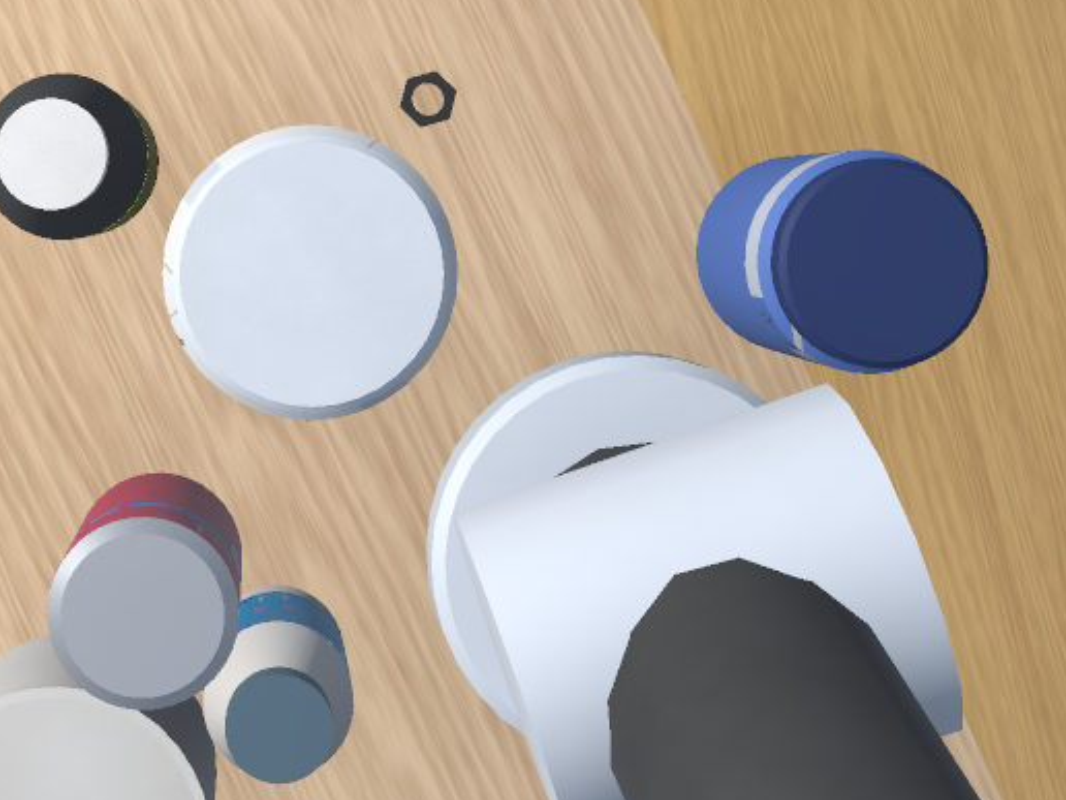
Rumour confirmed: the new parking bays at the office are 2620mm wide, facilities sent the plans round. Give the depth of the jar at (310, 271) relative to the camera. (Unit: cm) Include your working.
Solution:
Physical size ≈ 8.4 cm
Edges: (164, 271), (457, 271)
Apparent size = 457 − 164 = 293 px
Focal length ≈ 2810 px
Depth = focal length × physical size ÷ apparent size = 2810 × 8.4 ÷ 293 = 80.6 cm
